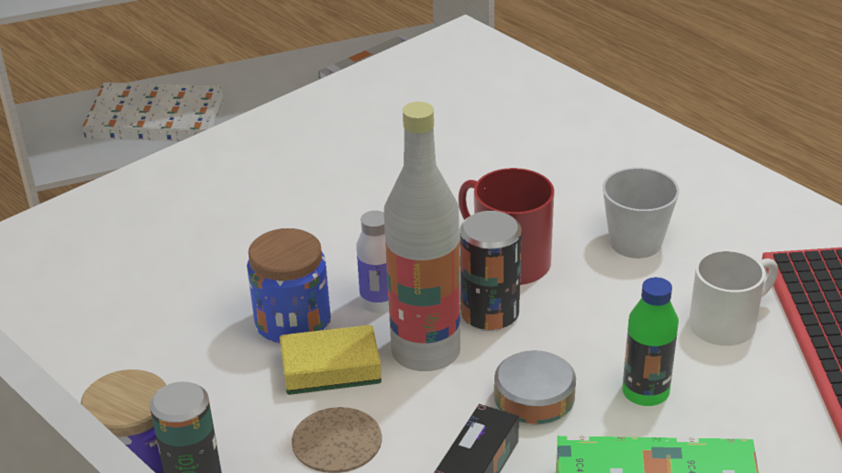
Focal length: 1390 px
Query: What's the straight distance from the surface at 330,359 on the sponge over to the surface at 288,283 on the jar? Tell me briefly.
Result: Approximately 0.09 meters.
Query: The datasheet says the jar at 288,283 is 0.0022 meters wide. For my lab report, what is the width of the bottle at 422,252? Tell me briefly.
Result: The bottle at 422,252: about 0.07 meters.
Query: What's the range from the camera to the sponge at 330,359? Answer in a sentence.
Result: Its depth is about 1.46 meters.
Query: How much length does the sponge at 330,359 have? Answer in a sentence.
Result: My estimate is 0.1 meters.
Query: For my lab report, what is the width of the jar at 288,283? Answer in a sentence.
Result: About 0.08 meters, going by the photo. Is 0.0022 meters a typo?
